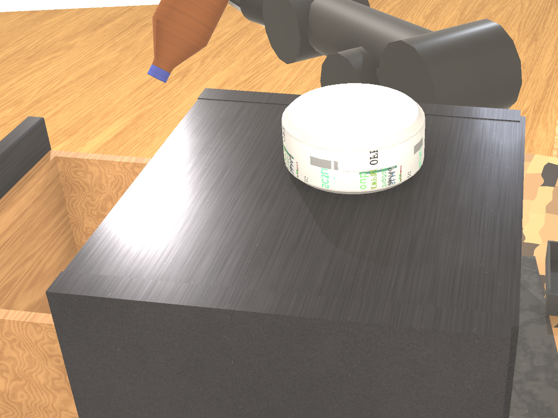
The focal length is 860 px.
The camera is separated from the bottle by 125.8 centimeters.
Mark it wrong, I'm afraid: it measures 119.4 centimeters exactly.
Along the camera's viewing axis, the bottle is 119.4 centimeters out.
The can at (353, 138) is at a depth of 45.7 centimeters.
